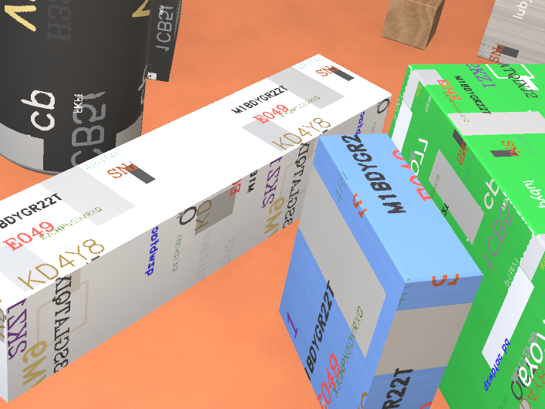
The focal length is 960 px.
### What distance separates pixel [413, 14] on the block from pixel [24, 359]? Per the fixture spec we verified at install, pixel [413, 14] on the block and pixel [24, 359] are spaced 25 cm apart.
25 cm

